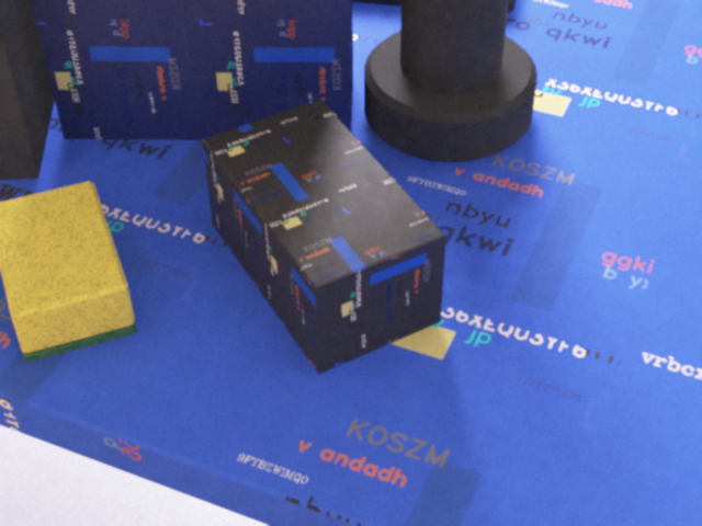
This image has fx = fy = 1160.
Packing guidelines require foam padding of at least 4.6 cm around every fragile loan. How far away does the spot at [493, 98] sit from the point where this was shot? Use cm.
65.8

